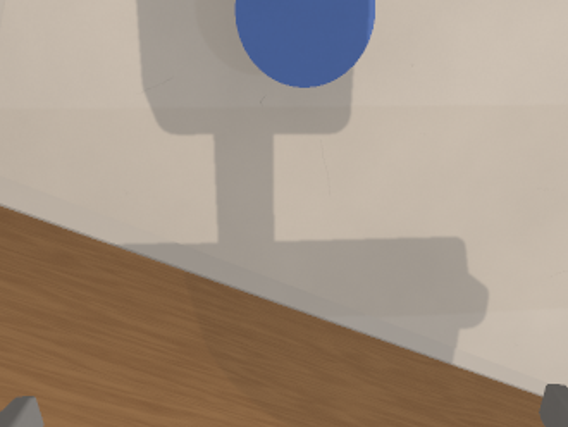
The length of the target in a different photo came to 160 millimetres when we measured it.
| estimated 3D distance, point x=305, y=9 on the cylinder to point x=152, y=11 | 52 millimetres |
